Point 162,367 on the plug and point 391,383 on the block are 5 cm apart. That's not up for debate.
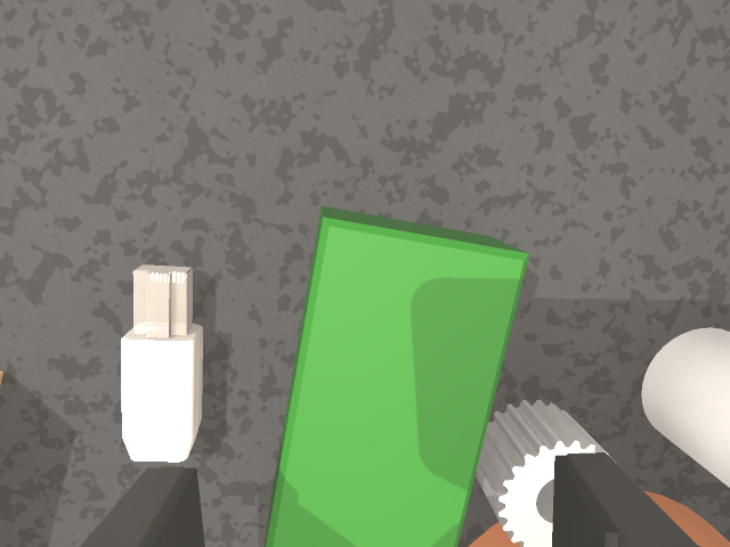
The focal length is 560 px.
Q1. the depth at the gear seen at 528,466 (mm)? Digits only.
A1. 125

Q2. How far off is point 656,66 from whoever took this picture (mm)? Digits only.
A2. 131

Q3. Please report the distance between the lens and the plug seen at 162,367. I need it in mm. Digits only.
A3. 120

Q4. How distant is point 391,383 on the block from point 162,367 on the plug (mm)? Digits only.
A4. 50

